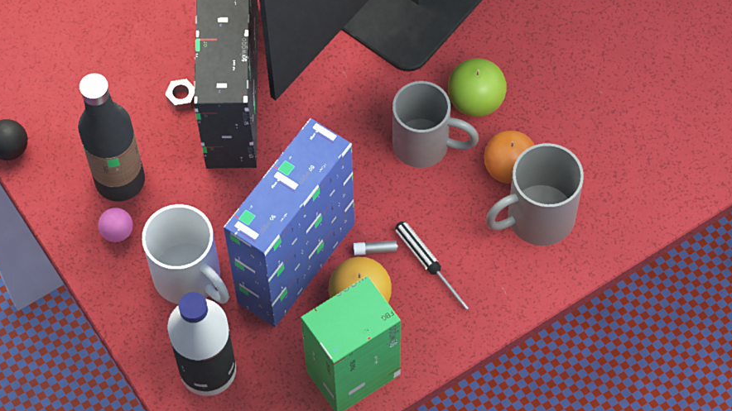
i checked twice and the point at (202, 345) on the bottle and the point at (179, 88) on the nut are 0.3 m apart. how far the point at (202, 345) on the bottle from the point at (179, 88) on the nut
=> 0.3 m.
